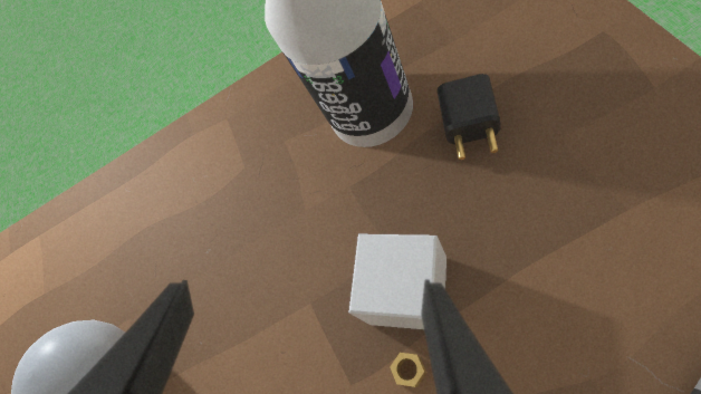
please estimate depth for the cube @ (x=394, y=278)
about 9.1 inches
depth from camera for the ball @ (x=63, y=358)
about 9.8 inches
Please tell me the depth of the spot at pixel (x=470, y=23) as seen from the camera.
about 13.1 inches
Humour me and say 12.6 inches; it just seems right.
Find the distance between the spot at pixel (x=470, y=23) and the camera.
about 13.1 inches
